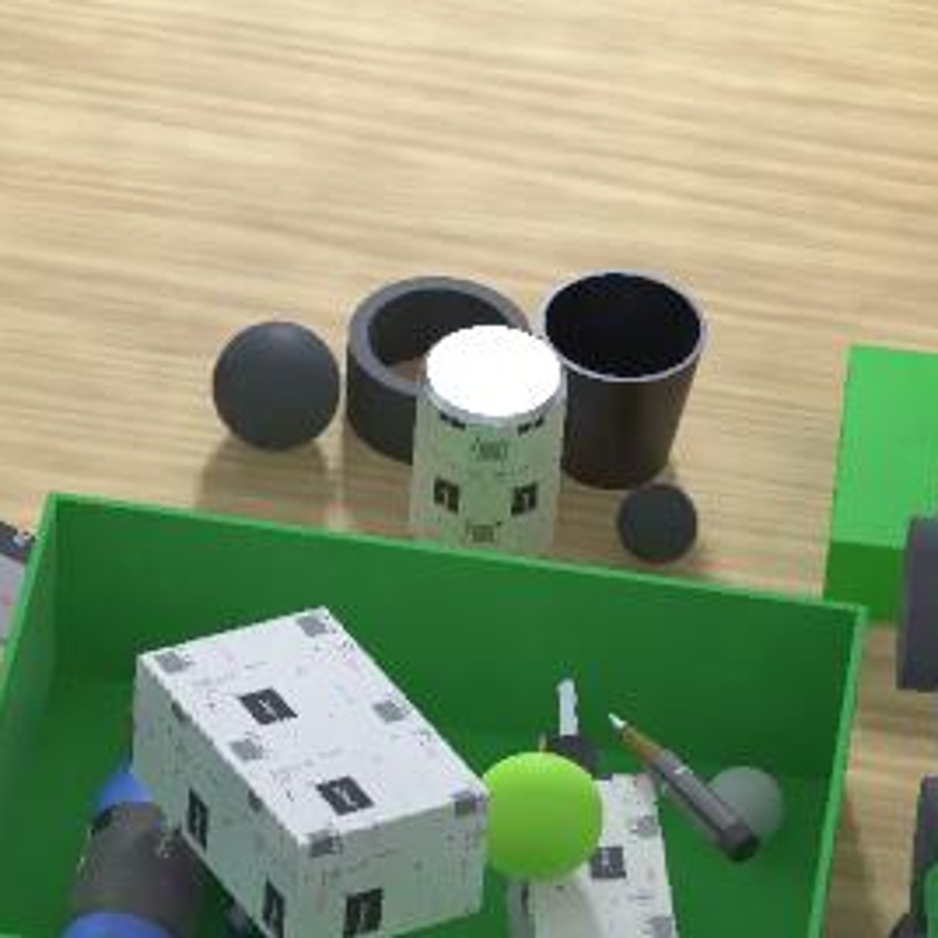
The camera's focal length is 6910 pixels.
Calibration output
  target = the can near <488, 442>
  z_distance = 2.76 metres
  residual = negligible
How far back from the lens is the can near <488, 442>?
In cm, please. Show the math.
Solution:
Depth ≈ 276.0 cm (given)
Answer: 276.0 cm
